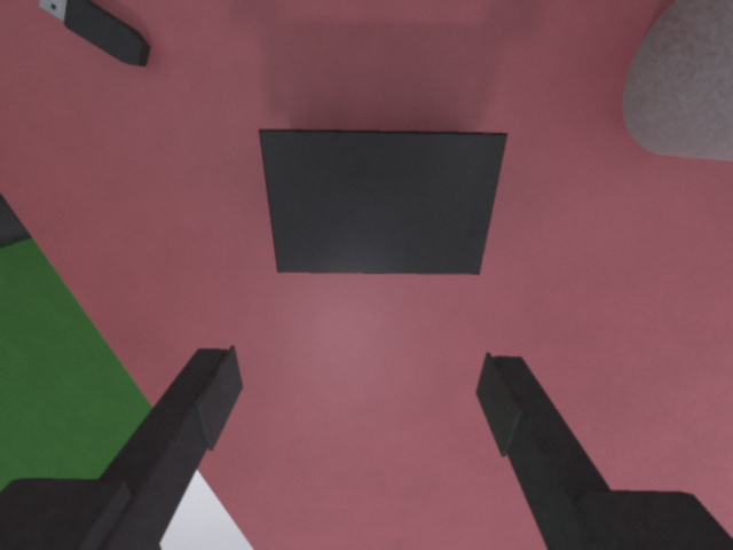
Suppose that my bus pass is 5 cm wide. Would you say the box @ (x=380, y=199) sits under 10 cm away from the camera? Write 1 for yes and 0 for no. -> 0
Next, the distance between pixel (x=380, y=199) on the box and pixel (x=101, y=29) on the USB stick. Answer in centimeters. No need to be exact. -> Somewhere around 15 cm.
